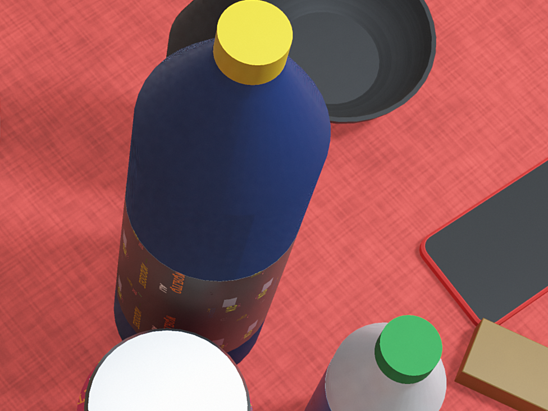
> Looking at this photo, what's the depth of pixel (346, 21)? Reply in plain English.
The distance between the lens and pixel (346, 21) is 0.945 m.
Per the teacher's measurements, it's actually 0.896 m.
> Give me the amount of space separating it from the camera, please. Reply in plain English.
Along the camera's viewing axis, pixel (346, 21) is 0.896 m out.
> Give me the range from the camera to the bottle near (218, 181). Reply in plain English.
The bottle near (218, 181) has a depth from the camera of 0.582 m.
